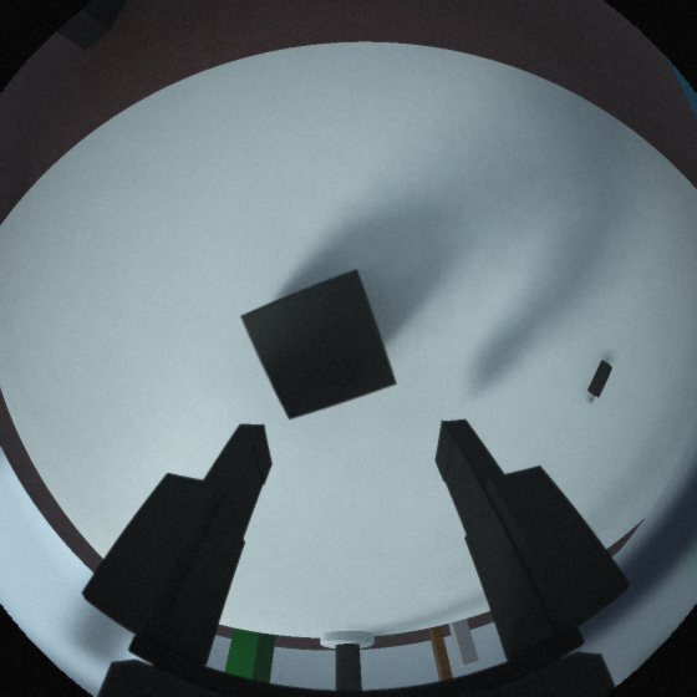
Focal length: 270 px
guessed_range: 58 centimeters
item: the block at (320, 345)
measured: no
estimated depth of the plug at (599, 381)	13 centimeters
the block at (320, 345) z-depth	8 centimeters
